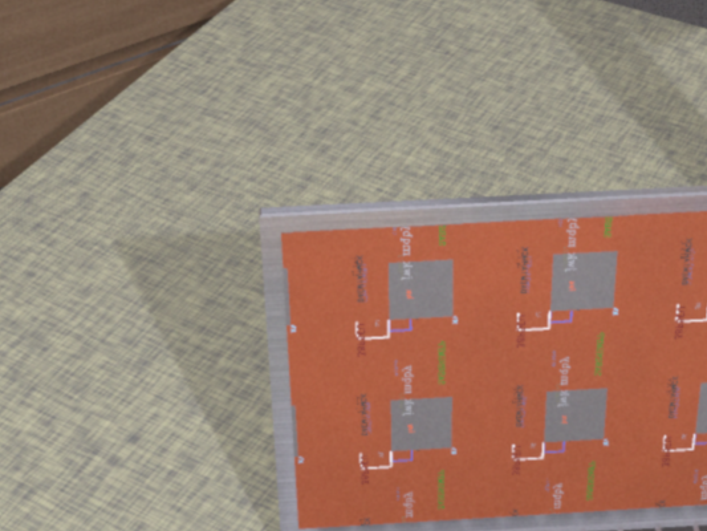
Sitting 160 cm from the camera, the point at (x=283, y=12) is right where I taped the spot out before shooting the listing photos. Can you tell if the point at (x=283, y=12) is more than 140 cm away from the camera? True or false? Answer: true
